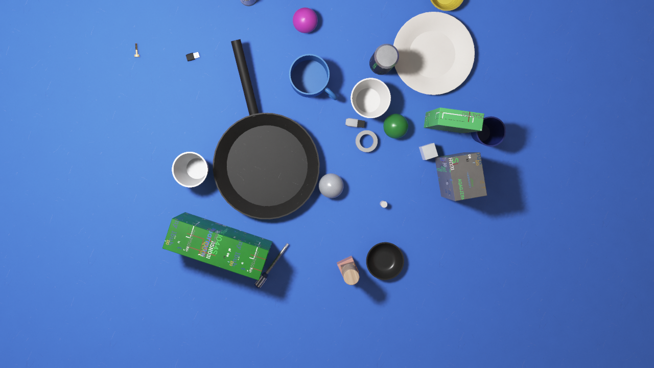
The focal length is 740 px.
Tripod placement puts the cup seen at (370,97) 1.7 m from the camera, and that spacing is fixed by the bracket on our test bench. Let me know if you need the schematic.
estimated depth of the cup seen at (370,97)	1.7 m
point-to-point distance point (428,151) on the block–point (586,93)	0.4 m
